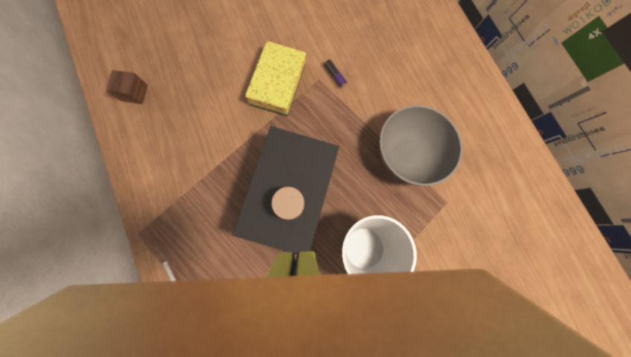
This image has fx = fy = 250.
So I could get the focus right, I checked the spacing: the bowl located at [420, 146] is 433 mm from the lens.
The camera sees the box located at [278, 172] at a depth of 348 mm.
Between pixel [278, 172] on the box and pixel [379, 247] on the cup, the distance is 198 mm.
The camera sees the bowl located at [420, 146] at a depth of 433 mm.
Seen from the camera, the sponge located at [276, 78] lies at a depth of 412 mm.
